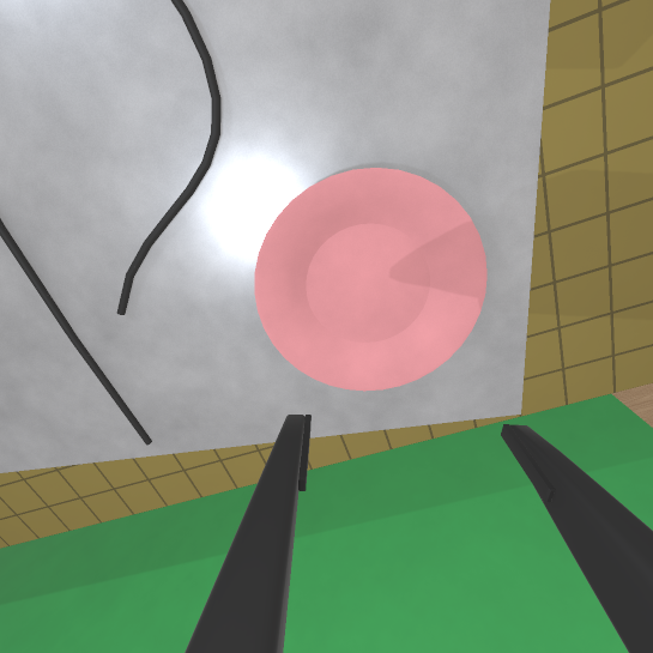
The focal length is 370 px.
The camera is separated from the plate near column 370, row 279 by 0.27 m.
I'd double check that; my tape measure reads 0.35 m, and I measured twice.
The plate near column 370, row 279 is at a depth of 0.35 m.
